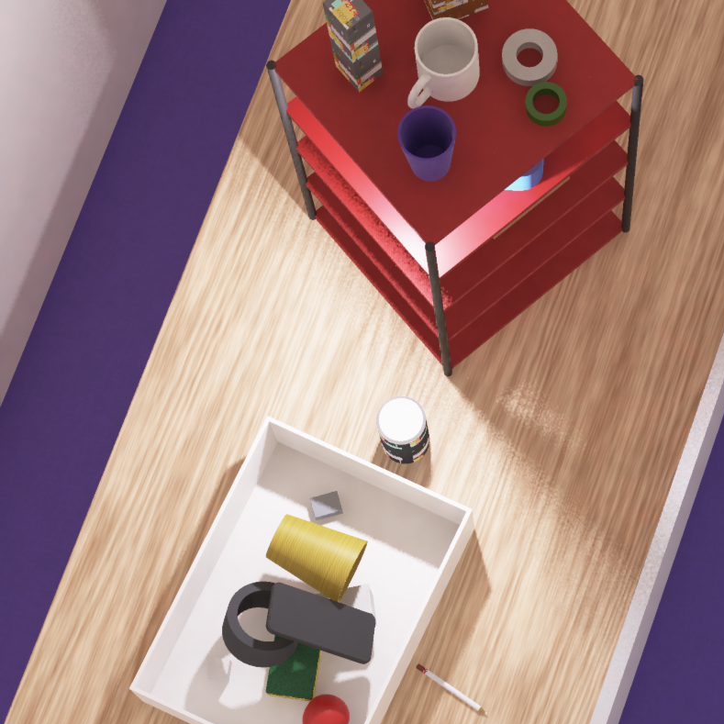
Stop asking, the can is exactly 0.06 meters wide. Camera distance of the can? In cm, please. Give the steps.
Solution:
Actual size = 6.0 cm (from the question)
Edges: (379, 434), (427, 425)
Apparent size = sqrt((427 - 379)^2 + (434 - 425)^2) = 49 px
Focal length: about 2660 px
Distance = focal length * actual size / apparent size = 2660 * 6.0 / 49 = 325.7 cm
